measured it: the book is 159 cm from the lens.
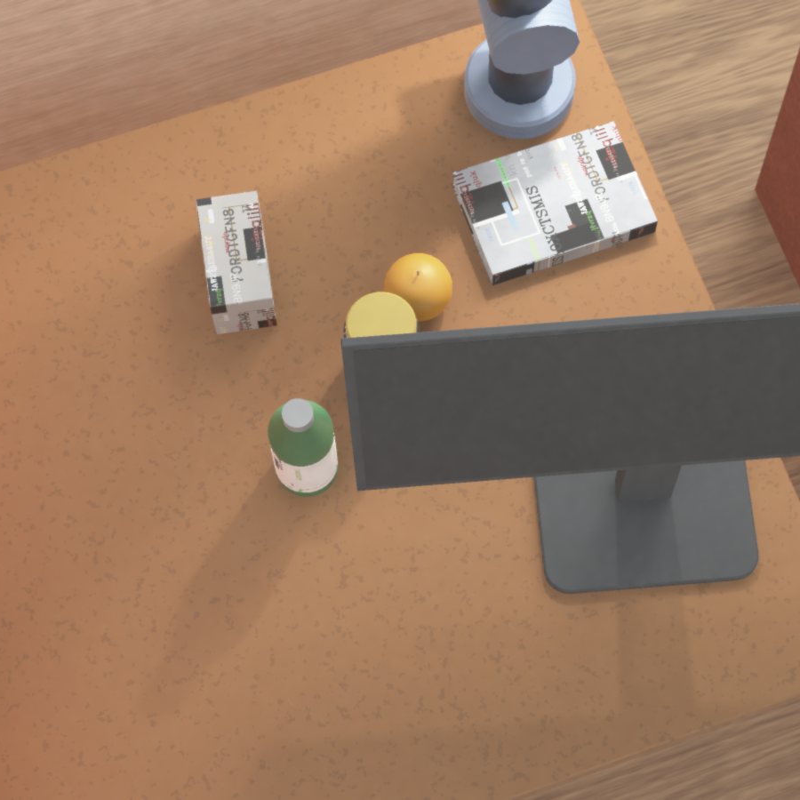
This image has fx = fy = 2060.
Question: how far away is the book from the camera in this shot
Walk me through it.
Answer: Depth = 159.0 cm (your figure)
Answer: 159.0 cm
